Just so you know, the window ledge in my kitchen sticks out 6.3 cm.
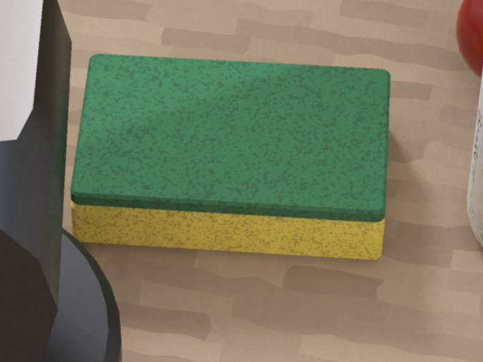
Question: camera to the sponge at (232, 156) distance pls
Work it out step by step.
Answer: Physical size ≈ 10.3 cm
Edges: (76, 148), (387, 164)
Apparent size = √((387 - 76)² + (164 - 148)²) = 311 px
Focal length ≈ 2620 px
Depth = focal length · physical size / apparent size = 2620 · 10.3 / 311 = 86.8 cm
